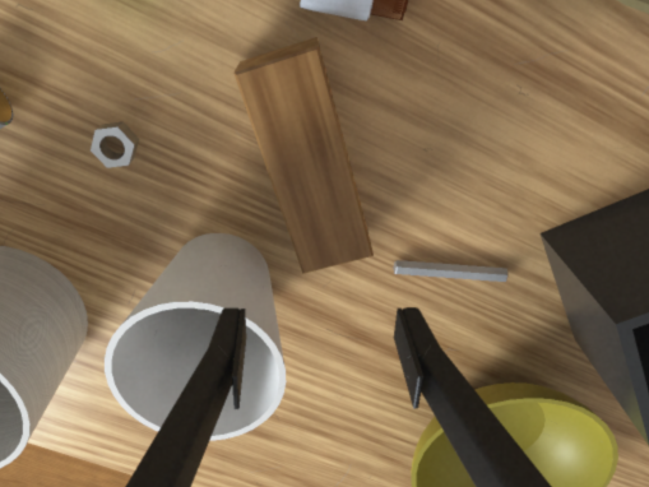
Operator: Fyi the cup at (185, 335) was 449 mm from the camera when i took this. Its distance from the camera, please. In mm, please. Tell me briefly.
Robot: The cup at (185, 335) sits 449 mm from the camera.
